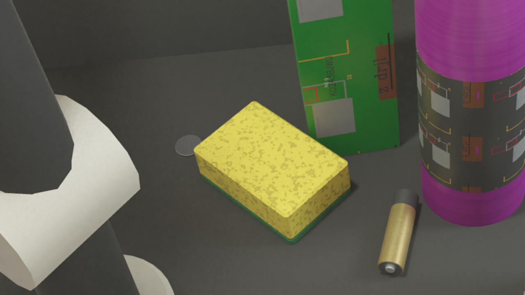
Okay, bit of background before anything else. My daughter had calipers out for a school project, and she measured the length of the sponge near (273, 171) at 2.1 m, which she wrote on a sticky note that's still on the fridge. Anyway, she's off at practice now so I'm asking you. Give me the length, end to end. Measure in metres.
It looks closer to 0.107 m, so I'd double-check that 2.1 m.
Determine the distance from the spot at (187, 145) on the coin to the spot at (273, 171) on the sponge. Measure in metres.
0.103 m
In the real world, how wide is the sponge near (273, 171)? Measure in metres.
0.073 m
